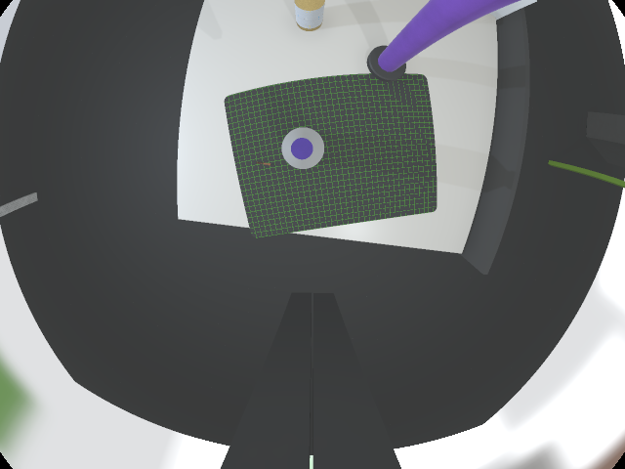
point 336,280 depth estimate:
144.8 cm
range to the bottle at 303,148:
30.4 cm
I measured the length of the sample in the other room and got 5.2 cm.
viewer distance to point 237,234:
132.5 cm
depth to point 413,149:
50.5 cm
